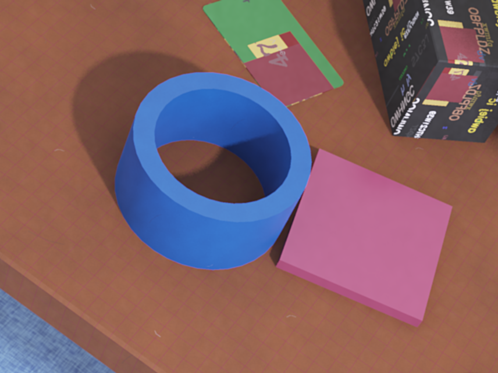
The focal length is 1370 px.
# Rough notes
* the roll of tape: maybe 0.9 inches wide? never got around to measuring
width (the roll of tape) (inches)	3.7
